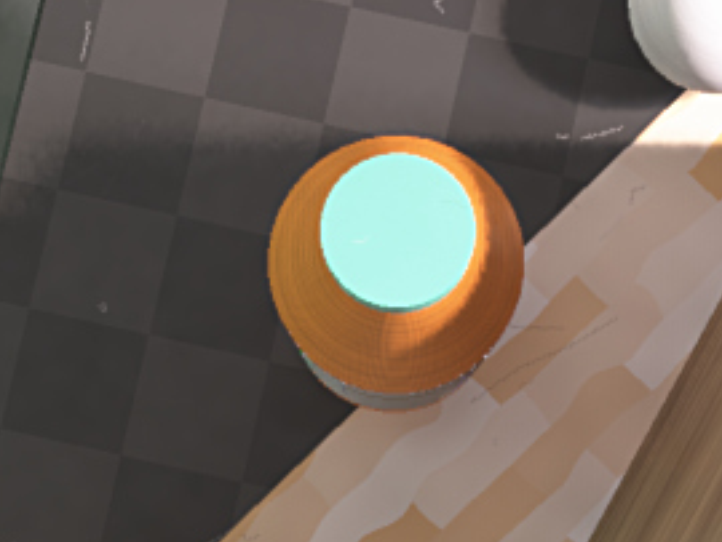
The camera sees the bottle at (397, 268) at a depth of 37 cm.
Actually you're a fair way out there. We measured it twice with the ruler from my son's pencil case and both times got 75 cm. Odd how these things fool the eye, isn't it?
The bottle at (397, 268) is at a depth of 75 cm.
